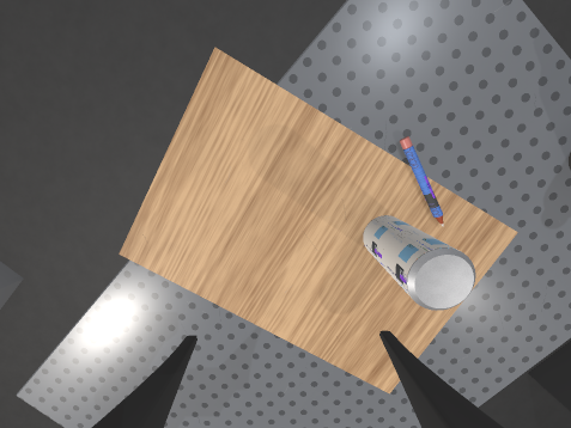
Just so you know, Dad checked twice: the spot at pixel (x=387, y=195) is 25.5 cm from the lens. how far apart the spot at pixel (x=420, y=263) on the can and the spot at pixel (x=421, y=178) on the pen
approximately 11 cm
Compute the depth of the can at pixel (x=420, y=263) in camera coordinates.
approximately 16.1 cm
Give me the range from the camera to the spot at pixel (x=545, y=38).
approximately 23.1 cm
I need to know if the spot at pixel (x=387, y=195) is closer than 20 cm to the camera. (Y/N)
N
